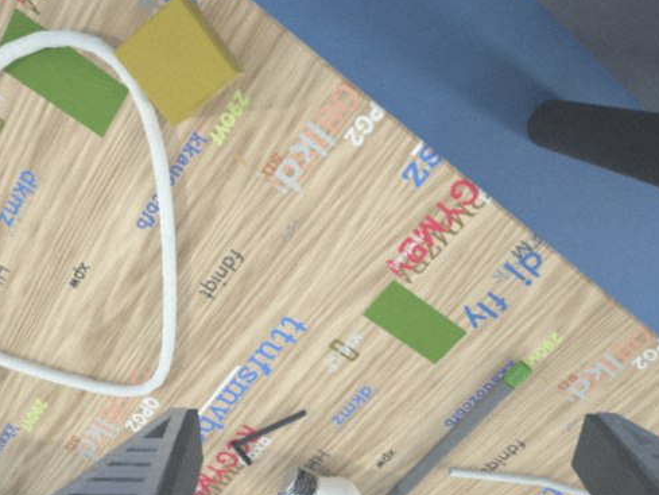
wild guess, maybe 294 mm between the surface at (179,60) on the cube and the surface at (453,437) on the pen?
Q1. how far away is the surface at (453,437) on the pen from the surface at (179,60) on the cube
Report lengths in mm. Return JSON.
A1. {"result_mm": 248}

